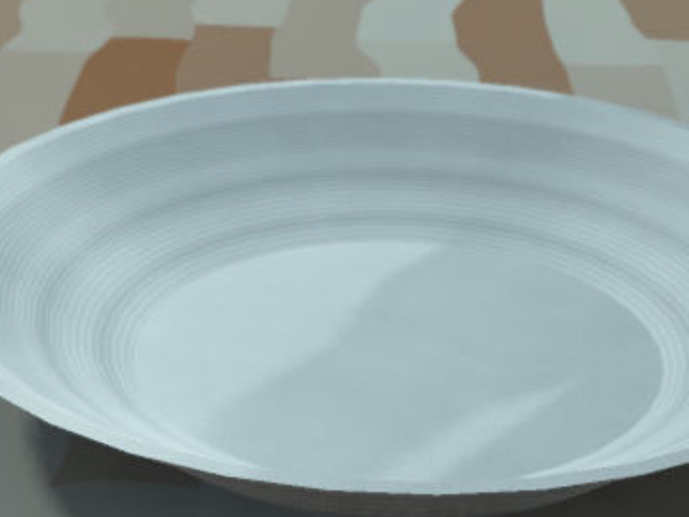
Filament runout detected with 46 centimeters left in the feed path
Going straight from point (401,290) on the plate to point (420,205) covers 3 centimeters.
